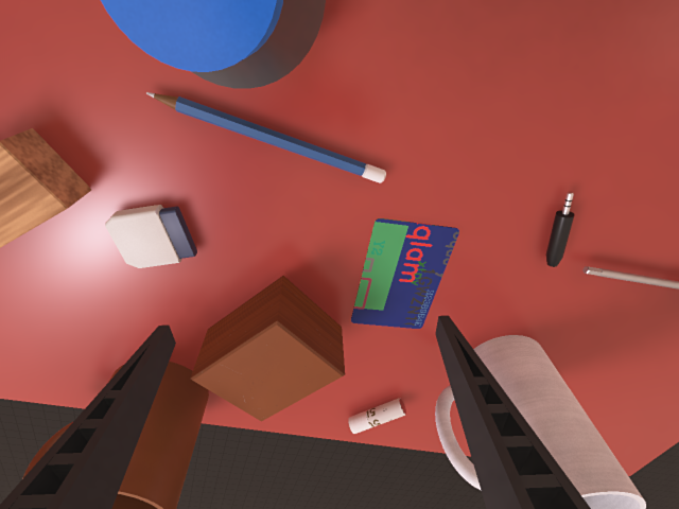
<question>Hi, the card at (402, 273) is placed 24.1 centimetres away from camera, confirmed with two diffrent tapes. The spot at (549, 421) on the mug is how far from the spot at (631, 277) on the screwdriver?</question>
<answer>11 centimetres</answer>
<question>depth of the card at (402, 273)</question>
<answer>24.1 centimetres</answer>
